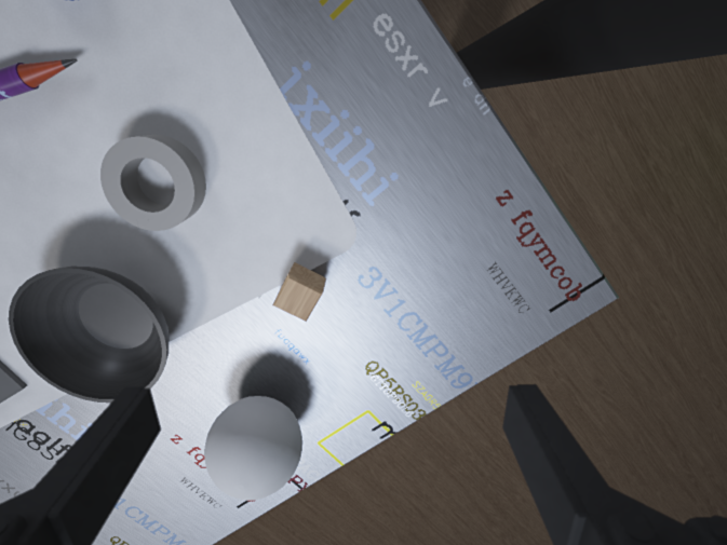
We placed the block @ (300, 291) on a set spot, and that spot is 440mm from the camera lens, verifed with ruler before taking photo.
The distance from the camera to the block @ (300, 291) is 440mm.
